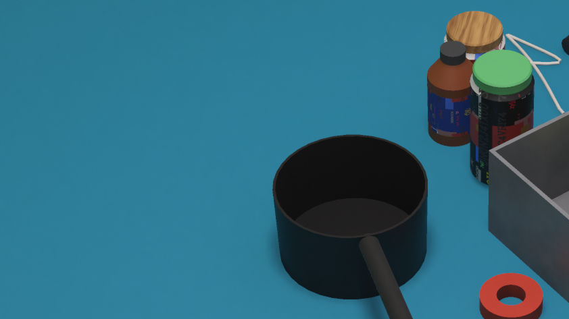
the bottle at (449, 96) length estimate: 13cm
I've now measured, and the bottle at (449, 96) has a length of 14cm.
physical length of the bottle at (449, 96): 14cm
